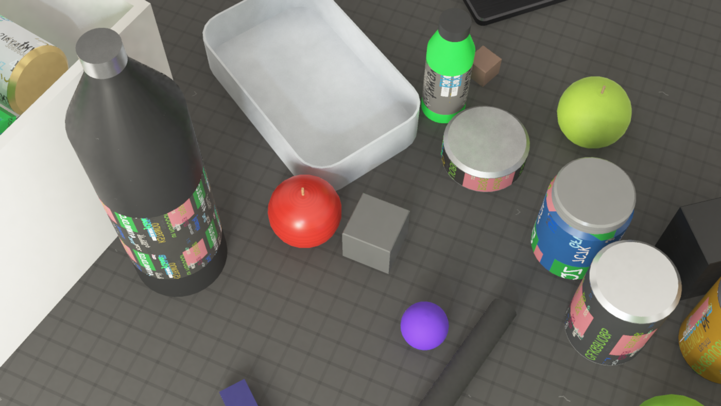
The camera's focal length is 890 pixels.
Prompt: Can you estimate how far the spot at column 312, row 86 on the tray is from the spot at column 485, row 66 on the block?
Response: 18.2 cm

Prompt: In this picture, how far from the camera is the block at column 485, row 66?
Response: 93 cm

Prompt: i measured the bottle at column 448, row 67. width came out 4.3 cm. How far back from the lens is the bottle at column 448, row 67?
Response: 81 cm

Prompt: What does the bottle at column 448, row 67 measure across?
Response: 4.3 cm

